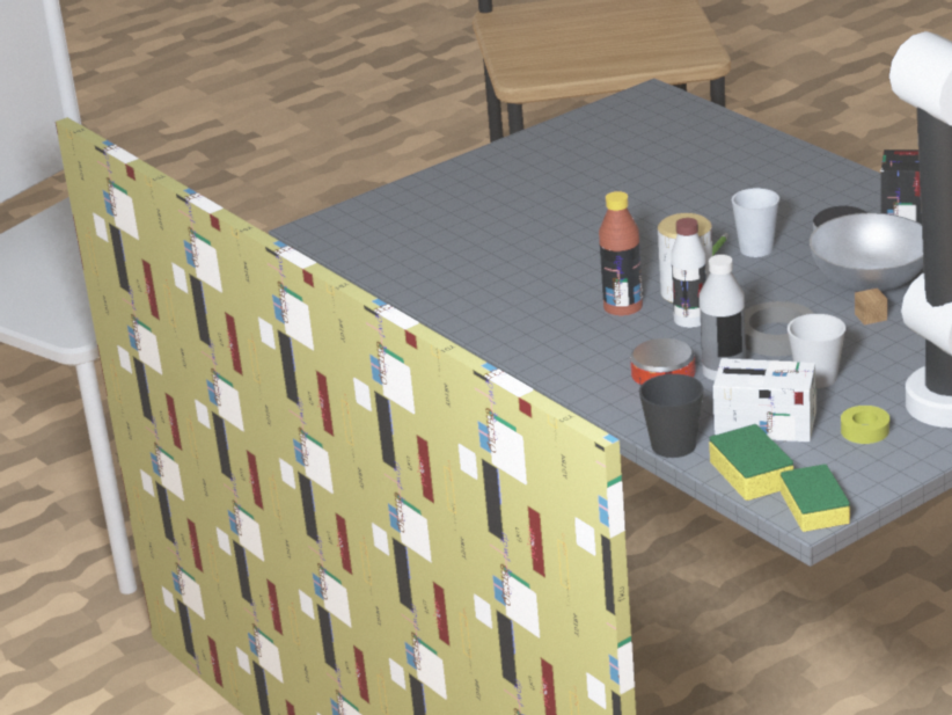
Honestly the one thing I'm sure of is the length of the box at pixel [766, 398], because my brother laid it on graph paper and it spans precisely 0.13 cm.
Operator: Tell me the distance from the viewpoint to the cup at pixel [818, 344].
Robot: 3.1 m
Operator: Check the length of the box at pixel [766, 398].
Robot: It looks closer to 0.13 m, so I'd double-check that 0.13 cm.
